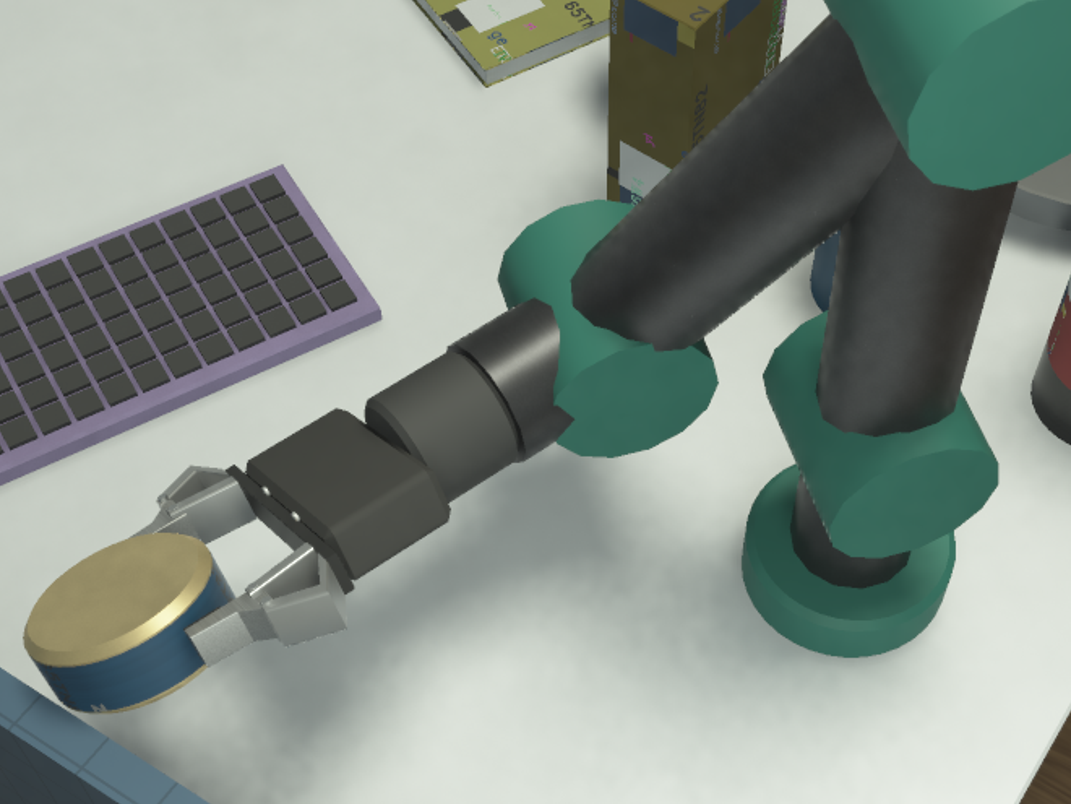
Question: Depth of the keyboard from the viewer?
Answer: 94 cm

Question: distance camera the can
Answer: 69 cm

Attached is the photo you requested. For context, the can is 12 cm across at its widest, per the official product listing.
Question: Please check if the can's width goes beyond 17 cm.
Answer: No

